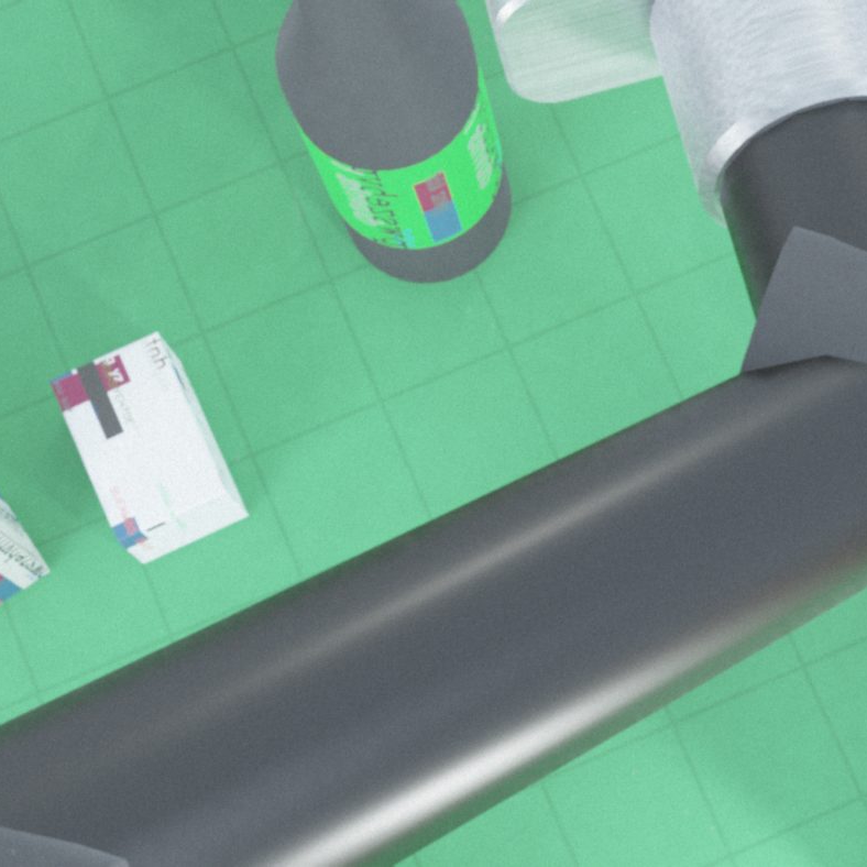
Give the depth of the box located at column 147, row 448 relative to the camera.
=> It's 84.8 cm away.
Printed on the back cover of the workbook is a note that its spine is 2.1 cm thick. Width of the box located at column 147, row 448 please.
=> The box located at column 147, row 448: about 4.2 cm.
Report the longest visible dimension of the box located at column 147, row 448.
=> Approximately 6.9 cm.
